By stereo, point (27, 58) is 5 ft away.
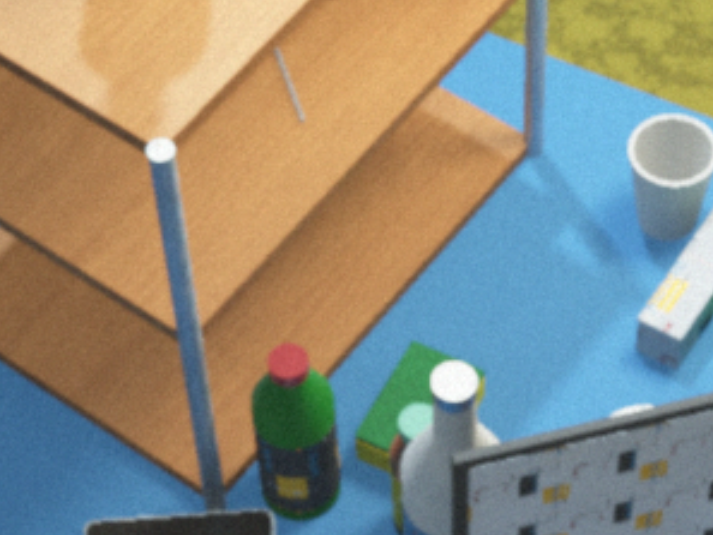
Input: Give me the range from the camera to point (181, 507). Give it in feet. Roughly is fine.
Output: around 6 ft
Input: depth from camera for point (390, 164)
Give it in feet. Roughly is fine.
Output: around 6 ft
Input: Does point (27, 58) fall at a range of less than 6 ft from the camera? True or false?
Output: true
